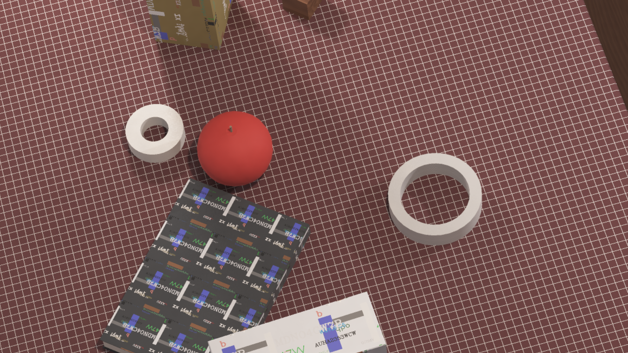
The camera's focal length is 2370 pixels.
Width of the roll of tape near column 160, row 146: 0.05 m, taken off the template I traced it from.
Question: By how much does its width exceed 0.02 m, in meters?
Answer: 0.03 m

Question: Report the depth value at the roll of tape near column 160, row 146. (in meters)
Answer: ~2.05 m

